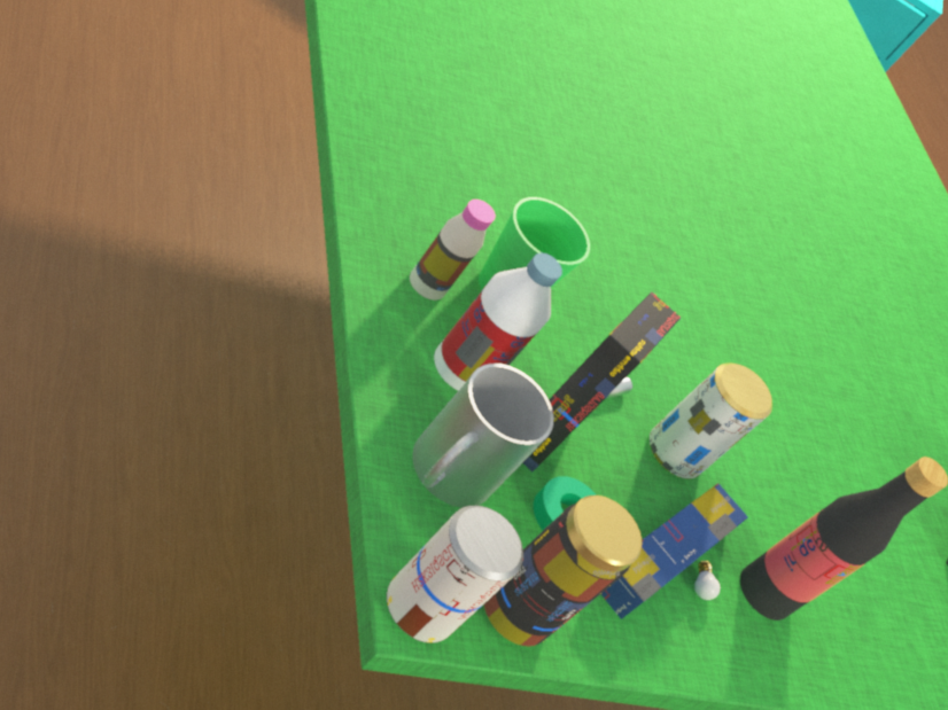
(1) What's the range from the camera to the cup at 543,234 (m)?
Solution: Approximately 1.41 m.
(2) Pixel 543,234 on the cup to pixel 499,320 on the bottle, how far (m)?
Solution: They're about 0.22 m apart.
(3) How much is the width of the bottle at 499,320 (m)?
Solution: 0.06 m, roughly.
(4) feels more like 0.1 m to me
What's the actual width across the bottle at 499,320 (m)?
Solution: That'd be about 0.06 m.
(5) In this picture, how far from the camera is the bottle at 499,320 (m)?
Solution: Estimated at 1.23 m.
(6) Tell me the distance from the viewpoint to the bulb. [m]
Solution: Roughly 1.24 m.
